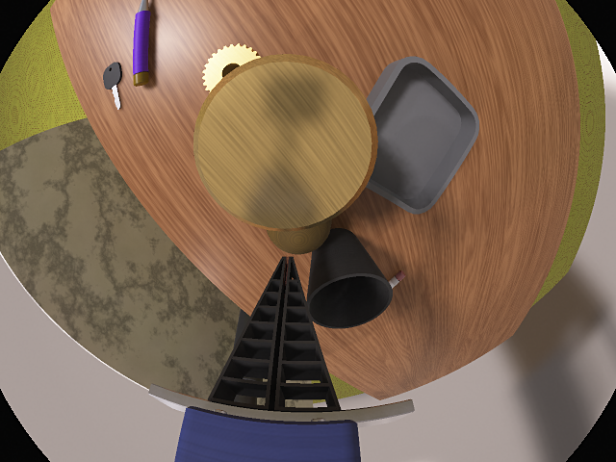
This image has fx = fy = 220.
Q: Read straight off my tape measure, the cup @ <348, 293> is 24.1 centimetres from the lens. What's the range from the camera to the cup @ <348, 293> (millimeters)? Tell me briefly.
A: Based on your figure, 241 mm.
